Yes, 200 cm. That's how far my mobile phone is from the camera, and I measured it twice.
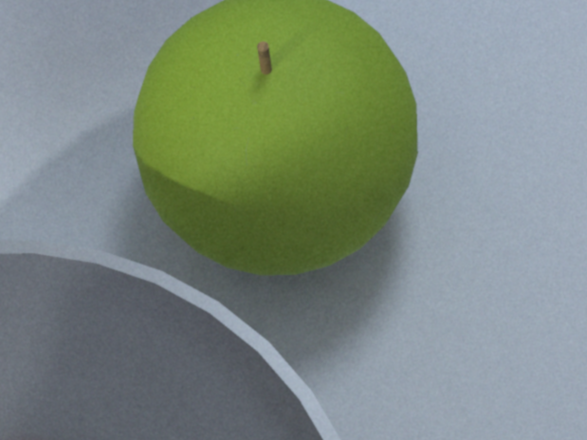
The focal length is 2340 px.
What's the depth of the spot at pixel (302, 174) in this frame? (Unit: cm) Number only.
50.4
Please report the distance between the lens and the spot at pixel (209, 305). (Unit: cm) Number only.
47.6
